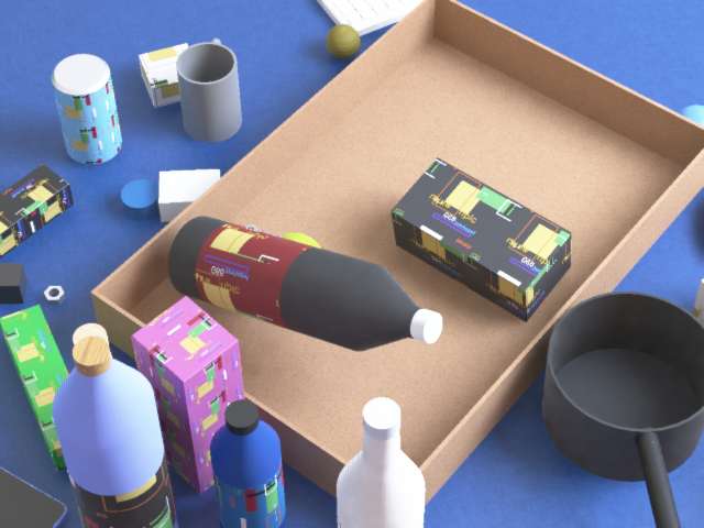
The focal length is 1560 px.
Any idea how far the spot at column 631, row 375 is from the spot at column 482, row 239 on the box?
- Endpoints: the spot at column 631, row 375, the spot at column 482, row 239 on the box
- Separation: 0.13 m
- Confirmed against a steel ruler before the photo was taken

0.13 m

